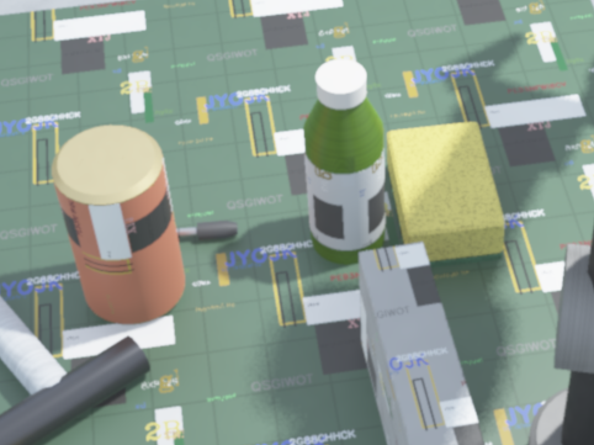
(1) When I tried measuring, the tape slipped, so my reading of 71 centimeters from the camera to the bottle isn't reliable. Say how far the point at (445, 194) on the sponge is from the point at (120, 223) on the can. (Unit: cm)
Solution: 22.2 centimeters
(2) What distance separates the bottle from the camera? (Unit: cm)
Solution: 86.1 centimeters
